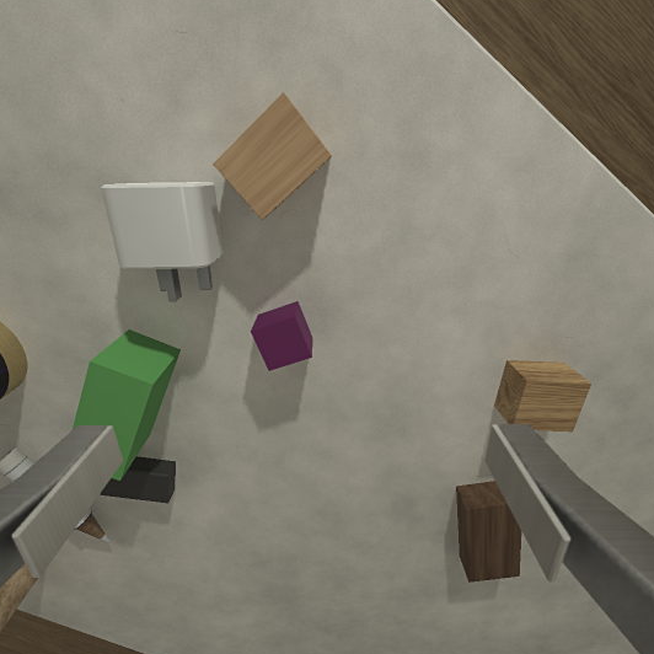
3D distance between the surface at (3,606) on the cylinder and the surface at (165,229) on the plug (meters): 0.308
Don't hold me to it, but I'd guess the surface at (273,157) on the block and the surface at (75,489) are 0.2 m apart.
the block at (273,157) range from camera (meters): 0.163
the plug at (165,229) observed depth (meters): 0.166
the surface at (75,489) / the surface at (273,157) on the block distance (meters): 0.142
